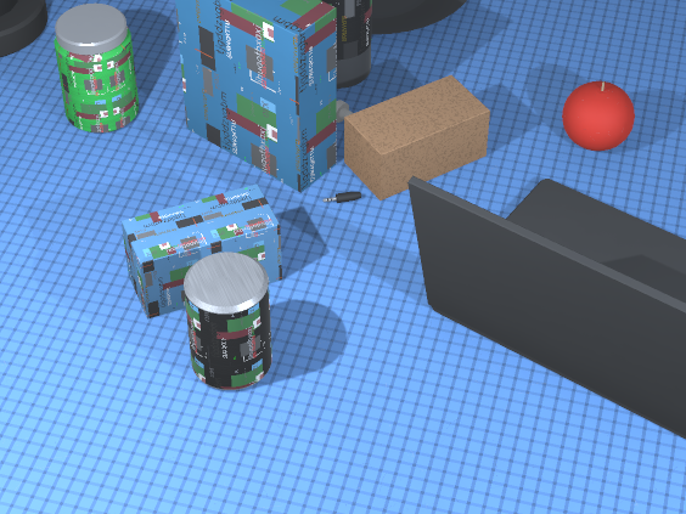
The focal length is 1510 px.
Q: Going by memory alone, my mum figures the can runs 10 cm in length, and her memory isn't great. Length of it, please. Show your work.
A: Depth ≈ 134.6 cm
Opposite edges: (224, 252), (233, 389)
Size in the image = √((233 − 224)² + (389 − 252)²) = 137 px
Real size = depth × size in the image ÷ focal length = 134.6 × 137 ÷ 1510 = 12.2 cm
